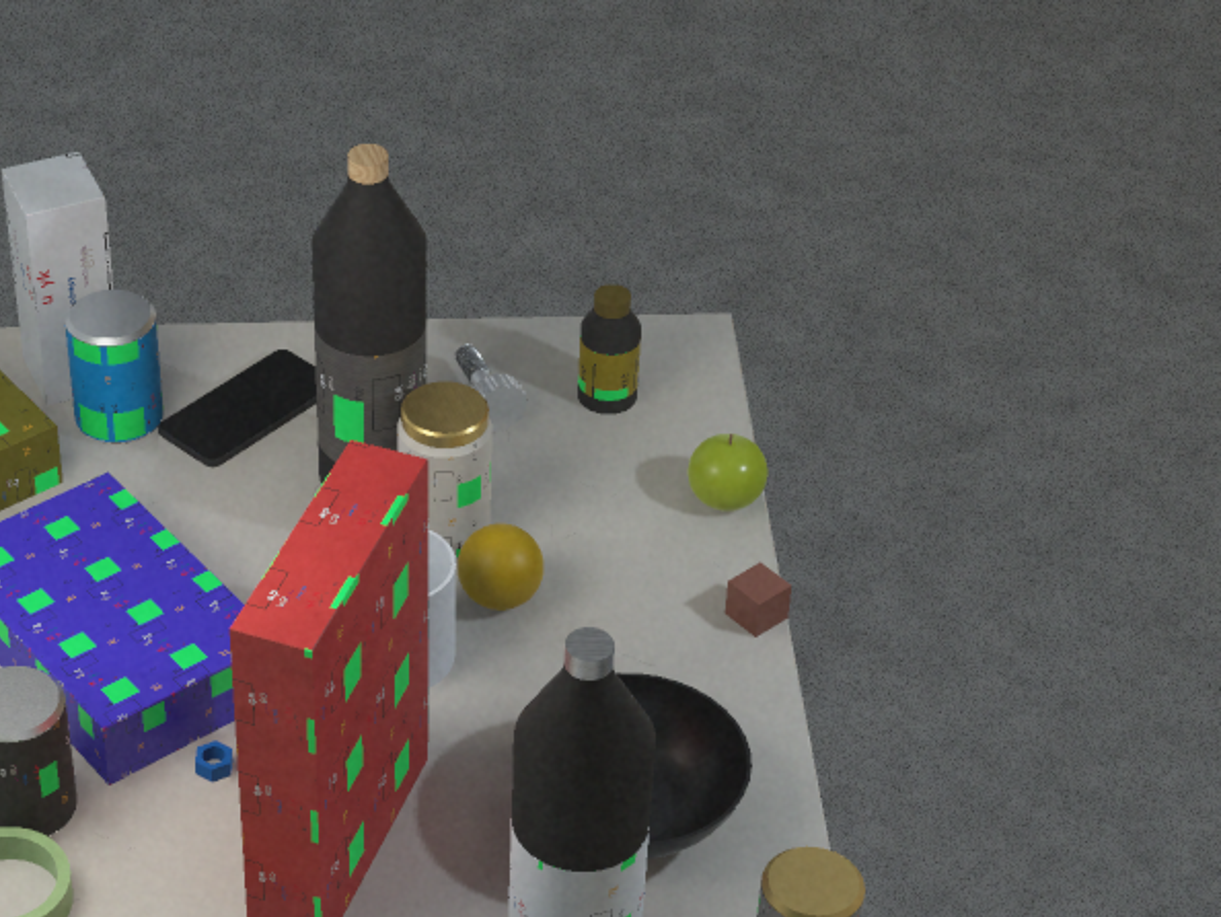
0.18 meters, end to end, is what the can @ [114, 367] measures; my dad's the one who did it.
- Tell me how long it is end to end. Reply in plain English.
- The longest visible dimension of the can @ [114, 367] is 0.18 meters.
